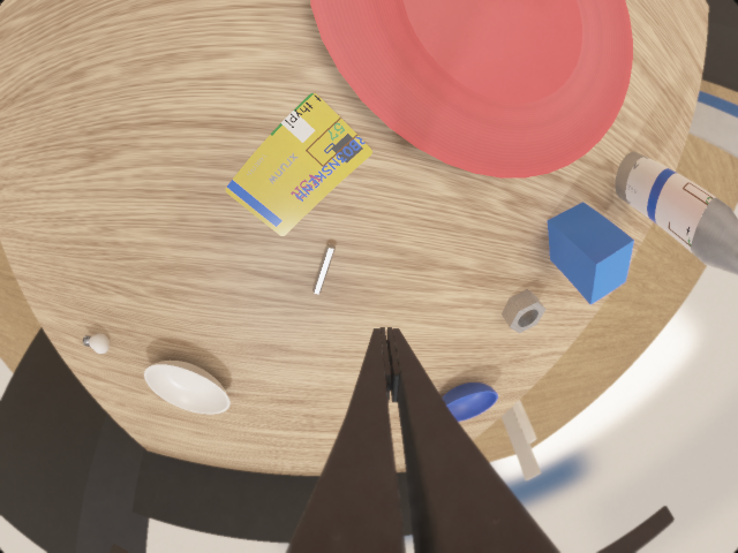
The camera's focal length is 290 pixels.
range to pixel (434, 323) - 26.9 centimeters
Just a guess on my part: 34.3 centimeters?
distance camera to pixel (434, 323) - 26.9 centimeters
